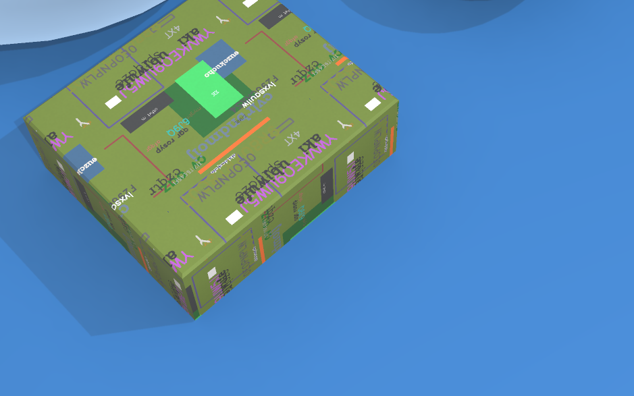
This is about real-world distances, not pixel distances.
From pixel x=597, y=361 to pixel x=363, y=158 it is 92mm.
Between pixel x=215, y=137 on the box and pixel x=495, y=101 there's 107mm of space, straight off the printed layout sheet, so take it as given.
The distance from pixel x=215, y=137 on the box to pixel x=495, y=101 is 107mm.
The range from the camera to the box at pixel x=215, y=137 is 359mm.
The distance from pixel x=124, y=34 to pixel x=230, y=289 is 116mm.
